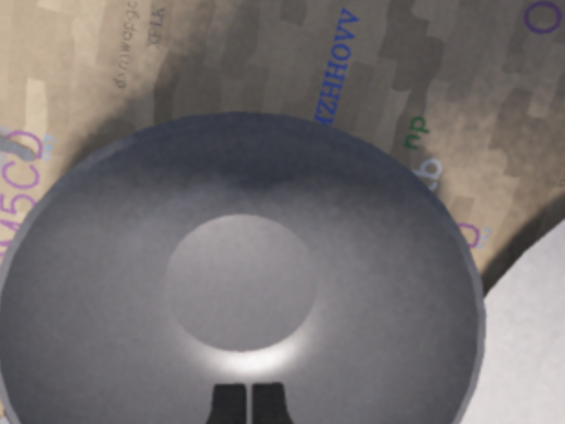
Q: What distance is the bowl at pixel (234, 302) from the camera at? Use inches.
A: The bowl at pixel (234, 302) sits about 9.4in away.
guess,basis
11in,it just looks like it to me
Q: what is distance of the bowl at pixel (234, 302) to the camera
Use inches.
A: The bowl at pixel (234, 302) sits about 9.4in away.
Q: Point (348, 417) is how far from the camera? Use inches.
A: I'd say 9.3in.
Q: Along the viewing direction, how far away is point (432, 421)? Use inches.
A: Its depth is about 8.2in.
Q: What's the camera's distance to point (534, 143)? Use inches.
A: I'd say 9.1in.
